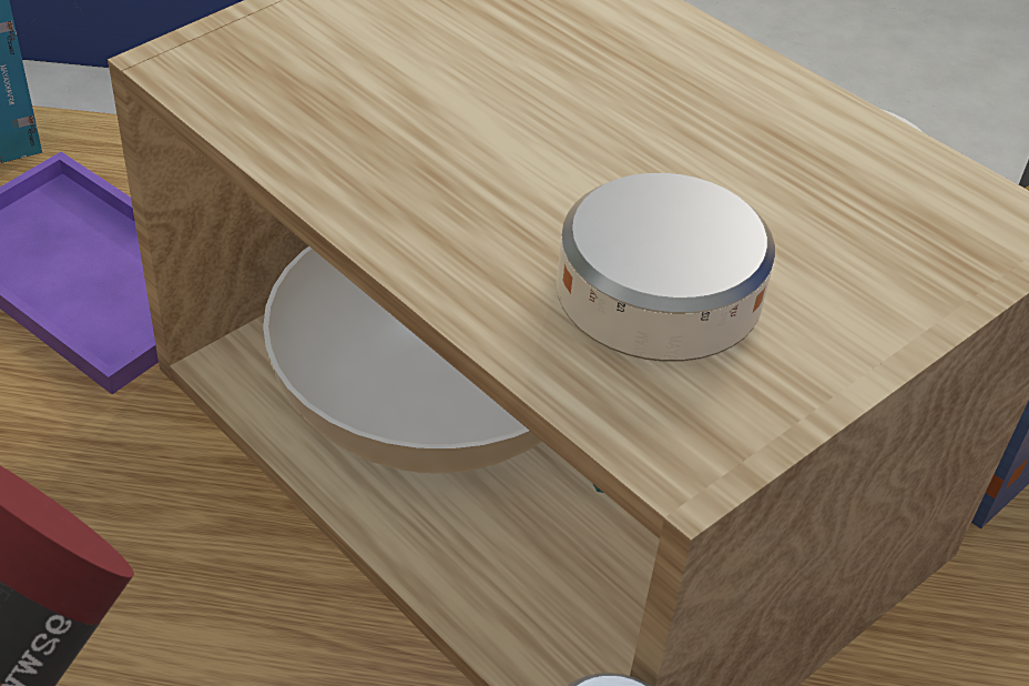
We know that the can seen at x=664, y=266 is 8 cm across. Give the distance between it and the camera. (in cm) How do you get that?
True size ≈ 8.0 cm (as stated)
Opposite edges: (560, 254), (769, 280)
Apparent size = √((769 - 560)² + (280 - 254)²) = 211 px
Focal length ≈ 1450 px
Distance from the camera = focal length · true size / apparent size = 1450 · 8.0 / 211 = 55.0 cm
